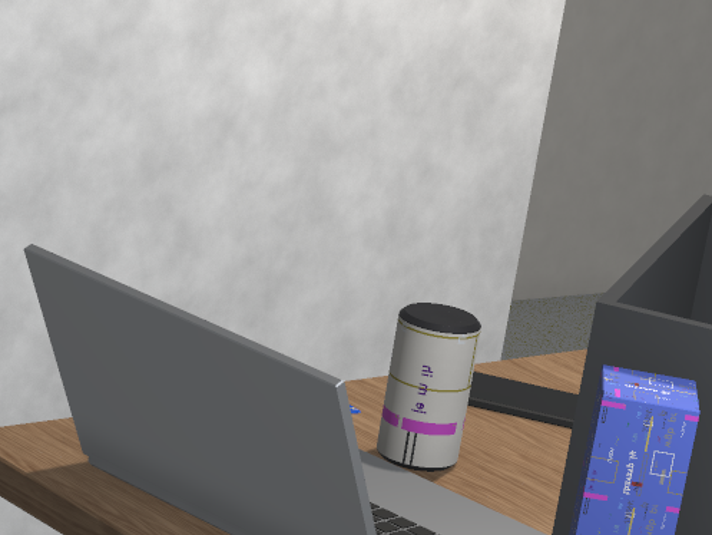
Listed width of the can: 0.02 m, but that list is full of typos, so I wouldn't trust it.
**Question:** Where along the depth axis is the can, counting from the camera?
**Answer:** 2.18 m.

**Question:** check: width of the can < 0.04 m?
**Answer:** No.

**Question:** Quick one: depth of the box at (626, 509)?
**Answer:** 1.89 m.

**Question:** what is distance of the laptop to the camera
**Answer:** 1.91 m.

